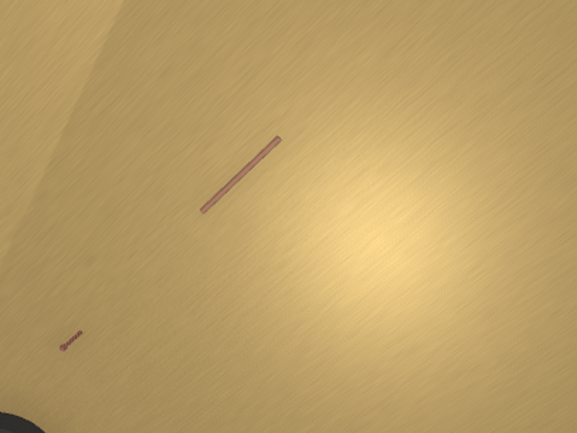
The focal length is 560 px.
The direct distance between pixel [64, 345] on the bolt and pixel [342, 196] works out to 22.9 centimeters.
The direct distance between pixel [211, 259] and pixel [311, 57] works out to 14.8 centimeters.
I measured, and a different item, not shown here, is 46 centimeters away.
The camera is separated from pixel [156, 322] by 40.3 centimeters.
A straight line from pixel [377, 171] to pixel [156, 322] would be 19 centimeters long.
